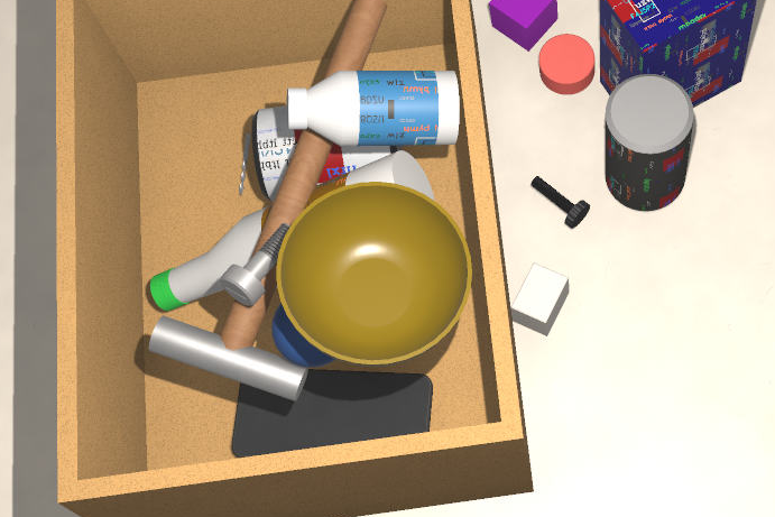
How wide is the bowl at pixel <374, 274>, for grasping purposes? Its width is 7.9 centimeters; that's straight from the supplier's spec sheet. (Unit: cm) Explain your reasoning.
Real span ≈ 7.9 cm (your figure)
So the width is 7.9 cm.
